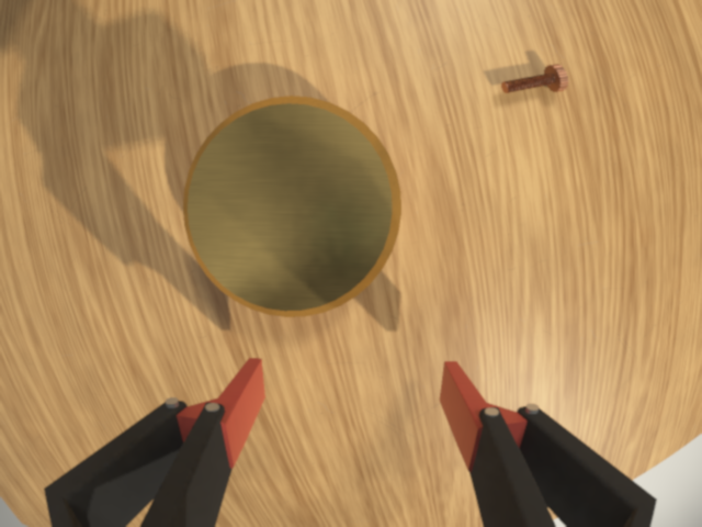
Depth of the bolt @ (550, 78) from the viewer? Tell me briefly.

It's 14 cm away.

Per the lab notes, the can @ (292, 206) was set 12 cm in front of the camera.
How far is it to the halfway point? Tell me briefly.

That would be 6 cm.

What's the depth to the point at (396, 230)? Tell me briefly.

Depth: 12 cm.

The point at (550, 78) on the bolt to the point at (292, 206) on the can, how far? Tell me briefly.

I get 13 cm.

